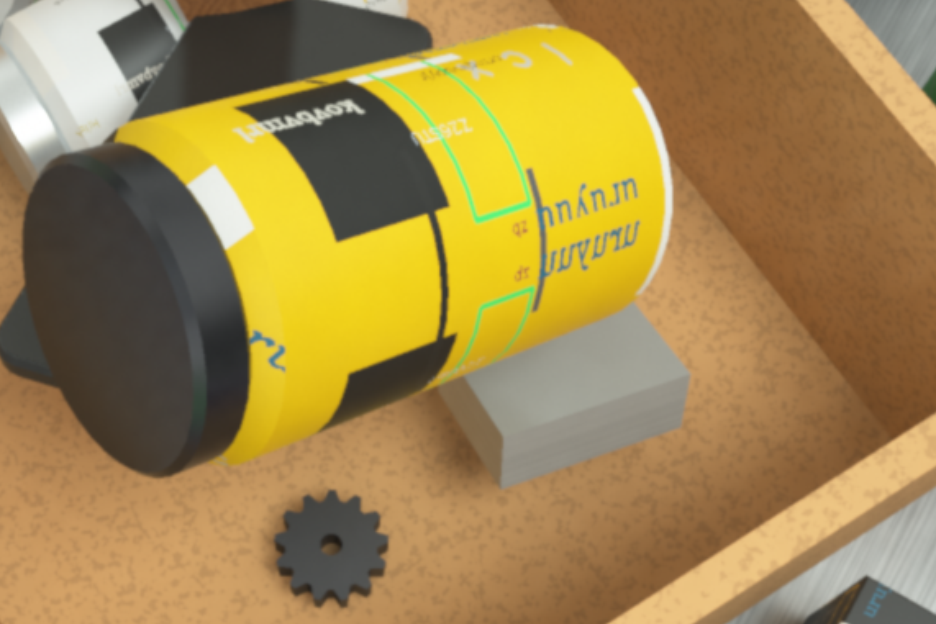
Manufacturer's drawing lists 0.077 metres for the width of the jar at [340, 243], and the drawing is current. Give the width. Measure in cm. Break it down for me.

Real size = 7.7 cm (given)
No estimate is needed, so the answer is 7.7 cm.
